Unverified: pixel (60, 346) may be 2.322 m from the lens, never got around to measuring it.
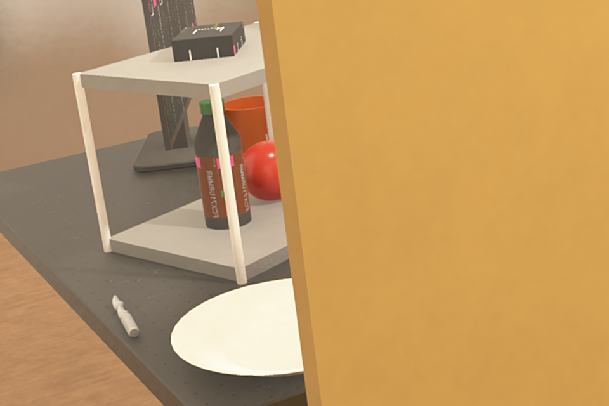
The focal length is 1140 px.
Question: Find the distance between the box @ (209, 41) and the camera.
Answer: Around 1.31 m.

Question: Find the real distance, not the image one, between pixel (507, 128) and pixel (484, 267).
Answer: Around 0.089 m.

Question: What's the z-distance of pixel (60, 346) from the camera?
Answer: Around 3.07 m.

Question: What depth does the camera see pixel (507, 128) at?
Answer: Around 0.706 m.

